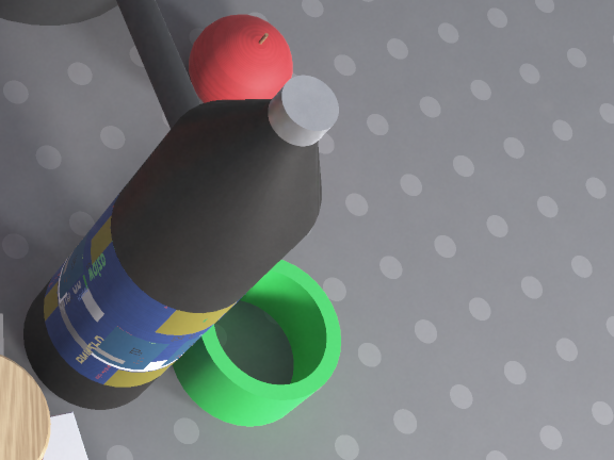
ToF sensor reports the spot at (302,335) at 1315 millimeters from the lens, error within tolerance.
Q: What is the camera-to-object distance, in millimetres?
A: 1315 mm
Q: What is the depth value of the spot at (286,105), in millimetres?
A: approximately 975 mm
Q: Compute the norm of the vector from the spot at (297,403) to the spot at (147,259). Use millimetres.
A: approximately 238 mm
